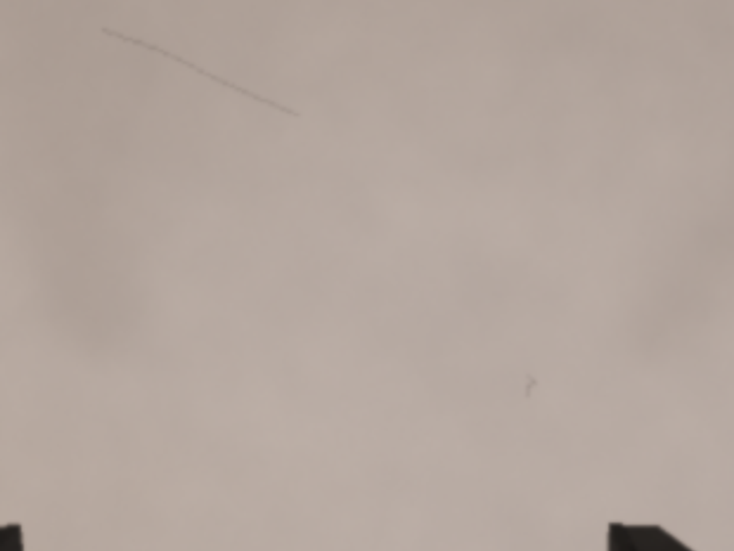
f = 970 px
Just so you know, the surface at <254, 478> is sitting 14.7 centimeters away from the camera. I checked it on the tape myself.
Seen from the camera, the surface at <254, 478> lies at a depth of 14.7 centimeters.
